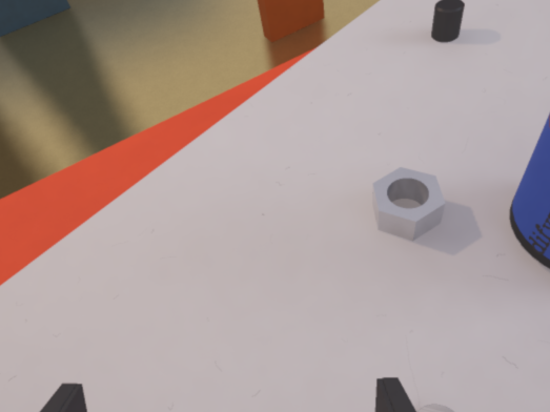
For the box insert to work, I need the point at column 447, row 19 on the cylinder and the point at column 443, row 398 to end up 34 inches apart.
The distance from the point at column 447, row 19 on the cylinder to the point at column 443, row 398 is 10.1 inches.
